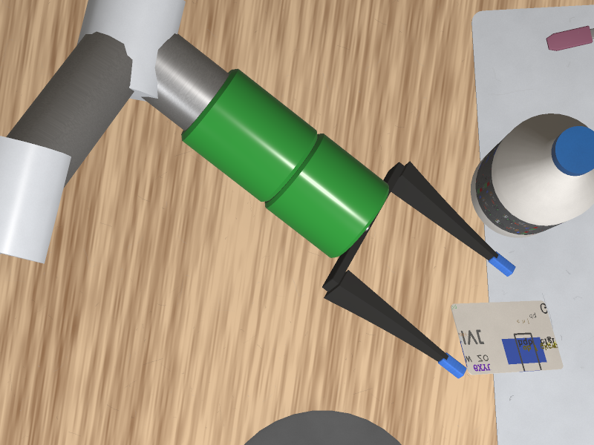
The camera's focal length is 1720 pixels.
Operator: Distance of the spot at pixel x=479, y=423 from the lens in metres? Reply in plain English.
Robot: Approximately 1.367 m.
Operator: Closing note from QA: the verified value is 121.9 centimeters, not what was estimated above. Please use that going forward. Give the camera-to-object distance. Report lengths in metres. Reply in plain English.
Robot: The camera is 1.219 m from the spot at pixel x=479, y=423.
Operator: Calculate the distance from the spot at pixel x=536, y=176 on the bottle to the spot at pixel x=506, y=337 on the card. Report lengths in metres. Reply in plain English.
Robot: 0.132 m
